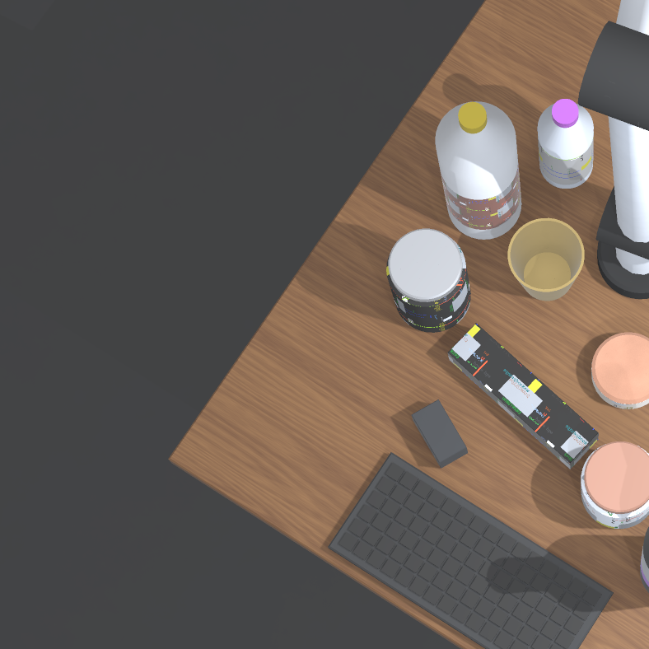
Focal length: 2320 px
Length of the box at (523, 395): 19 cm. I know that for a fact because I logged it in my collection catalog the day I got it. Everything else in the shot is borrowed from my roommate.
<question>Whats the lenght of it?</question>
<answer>19 cm.</answer>
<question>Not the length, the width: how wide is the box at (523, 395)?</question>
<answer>5 cm</answer>
